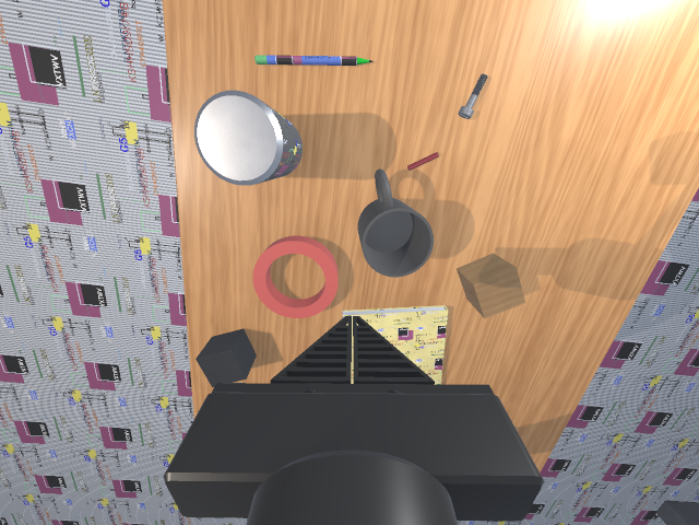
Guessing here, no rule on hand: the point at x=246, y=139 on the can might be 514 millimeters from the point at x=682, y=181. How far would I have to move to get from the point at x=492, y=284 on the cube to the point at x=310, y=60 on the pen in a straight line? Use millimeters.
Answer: 319 millimeters
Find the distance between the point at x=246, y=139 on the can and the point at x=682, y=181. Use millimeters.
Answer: 513 millimeters
